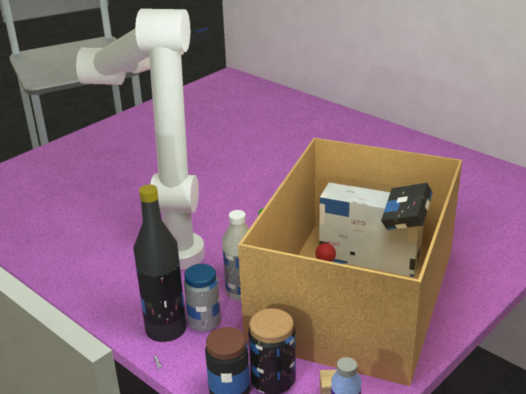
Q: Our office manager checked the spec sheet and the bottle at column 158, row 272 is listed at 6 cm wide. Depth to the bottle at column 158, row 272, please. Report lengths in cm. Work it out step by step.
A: Real size ≈ 6.0 cm, as given
Edge pixels: (135, 265), (179, 260)
Size in the image = √((179 - 135)² + (265 - 260)²) = 44 px
Focal length ≈ 760 px
Distance from the camera = focal length × real size / size in the image = 760 × 6.0 / 44 = 103.6 cm
